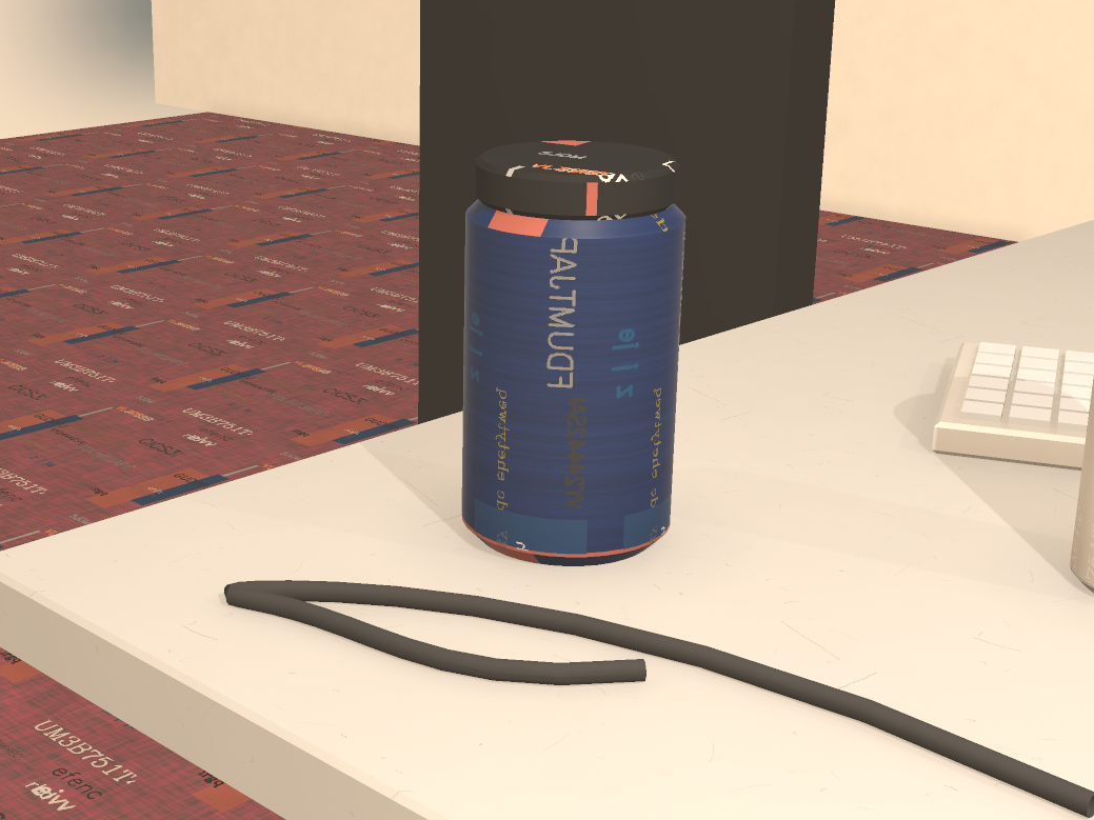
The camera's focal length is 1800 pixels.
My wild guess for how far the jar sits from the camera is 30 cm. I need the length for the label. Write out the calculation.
Distance from the camera: about 62.8 cm
Endpoints: (568, 565), (576, 141)
Size in pixels = sqrt((576 - 568)^2 + (565 - 141)^2) = 424 px
Real size = distance from the camera * size in pixels / focal length = 62.8 * 424 / 1800 = 14.8 cm
